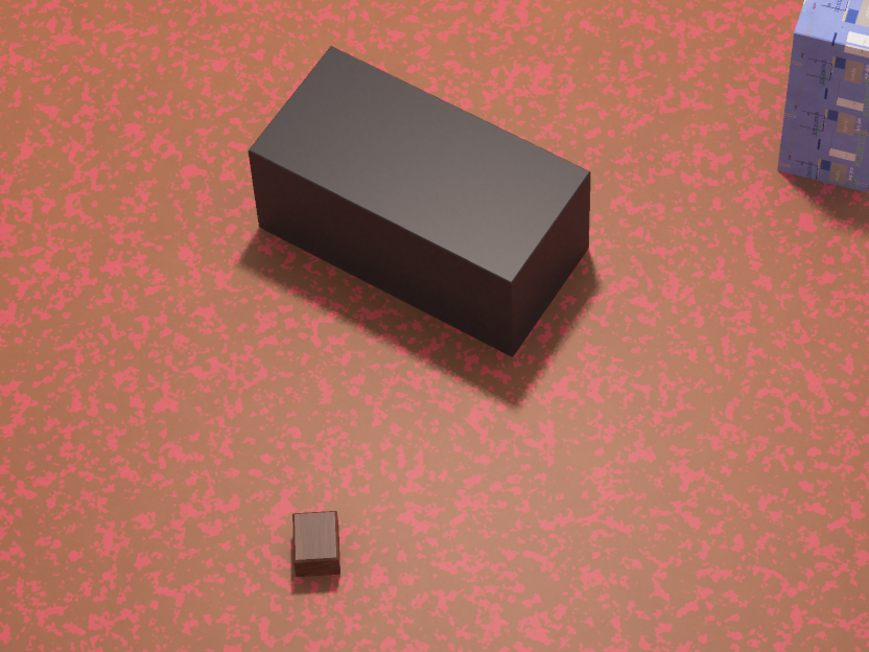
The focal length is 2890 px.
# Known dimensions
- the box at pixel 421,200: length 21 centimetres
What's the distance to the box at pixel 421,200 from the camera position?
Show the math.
Actual size = 21.0 cm (your figure)
Edge pixels: (271, 120), (569, 274)
Size in the image = sqrt((569 - 271)^2 + (274 - 120)^2) = 335 px
Depth = focal length * actual size / size in the image = 2890 * 21.0 / 335 = 181.2 cm
